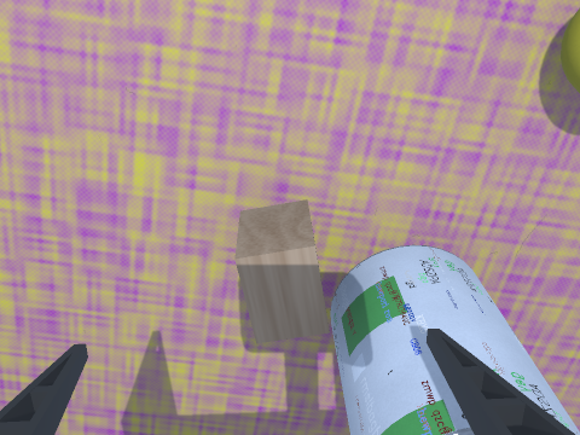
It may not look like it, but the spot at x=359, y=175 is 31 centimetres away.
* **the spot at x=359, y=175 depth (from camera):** 31 centimetres
